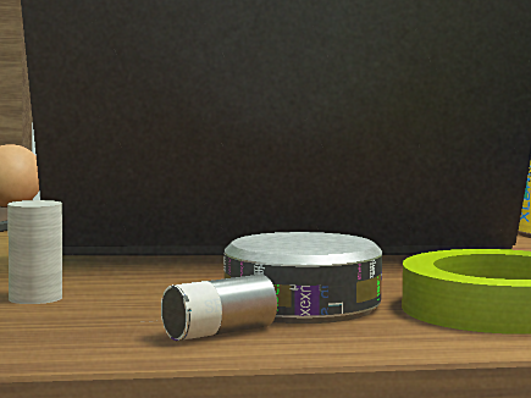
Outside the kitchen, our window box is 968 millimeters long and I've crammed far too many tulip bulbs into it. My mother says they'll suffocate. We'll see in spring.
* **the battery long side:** 55 millimeters
